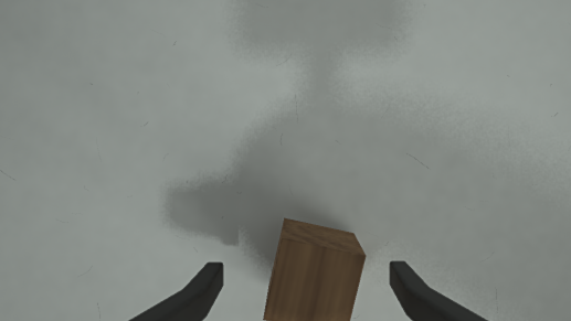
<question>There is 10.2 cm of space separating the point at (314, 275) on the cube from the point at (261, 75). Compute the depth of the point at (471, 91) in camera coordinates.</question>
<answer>20.2 cm</answer>
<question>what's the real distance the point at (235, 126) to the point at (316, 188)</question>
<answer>5.3 cm</answer>
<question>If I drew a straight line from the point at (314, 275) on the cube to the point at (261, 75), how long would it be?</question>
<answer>10.2 cm</answer>
